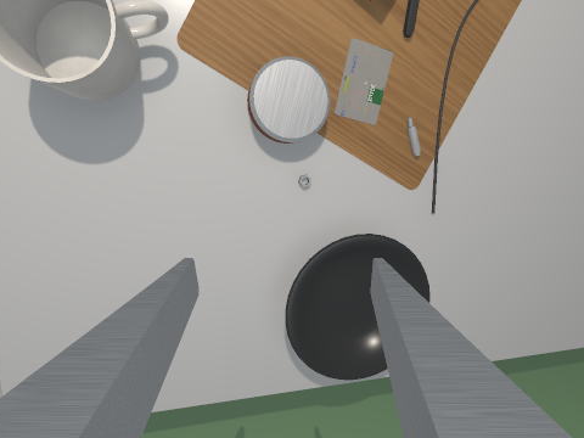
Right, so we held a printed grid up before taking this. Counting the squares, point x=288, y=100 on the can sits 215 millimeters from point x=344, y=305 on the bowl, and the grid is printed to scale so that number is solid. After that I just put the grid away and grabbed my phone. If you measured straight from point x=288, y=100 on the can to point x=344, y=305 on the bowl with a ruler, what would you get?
215 millimeters

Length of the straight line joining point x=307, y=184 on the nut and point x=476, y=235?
210 millimeters

